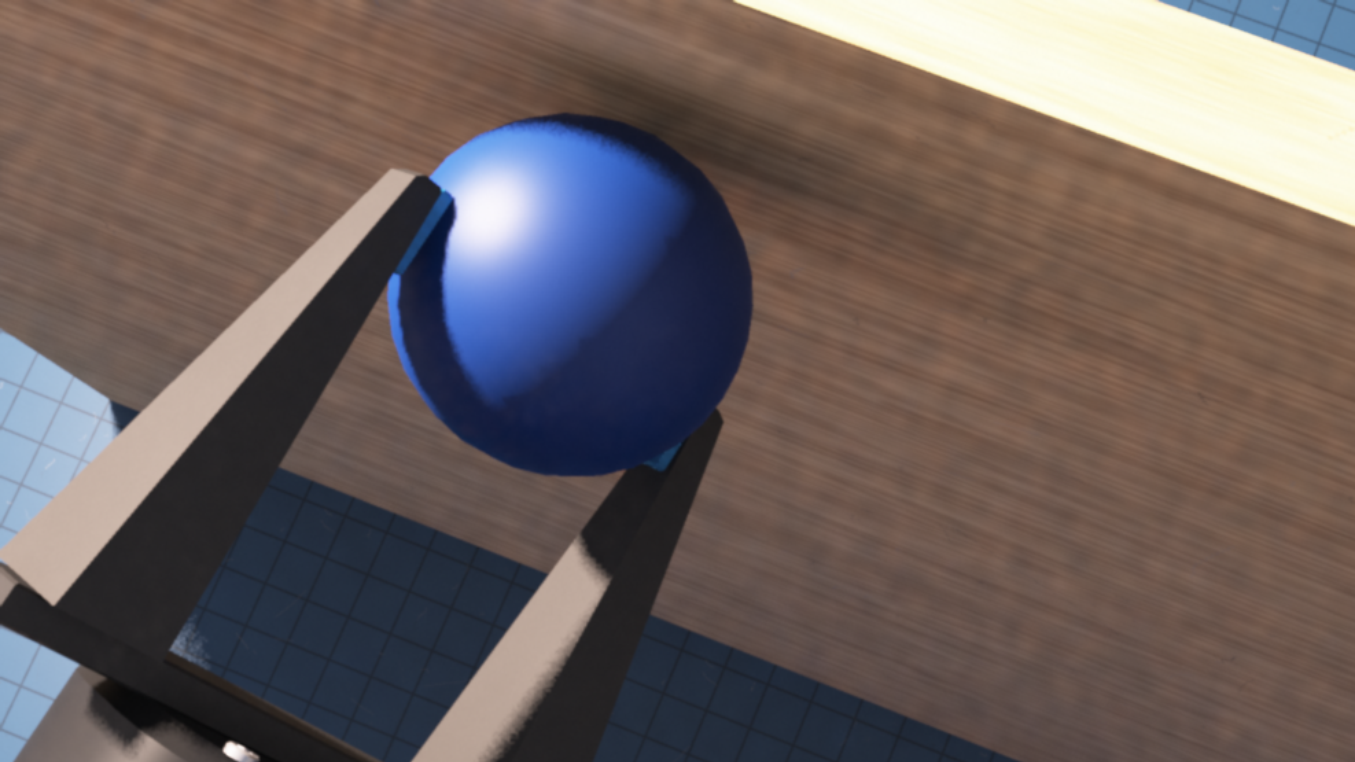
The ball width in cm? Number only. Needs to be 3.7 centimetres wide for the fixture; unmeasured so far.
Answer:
5.1
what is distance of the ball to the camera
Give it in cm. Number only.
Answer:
29.2
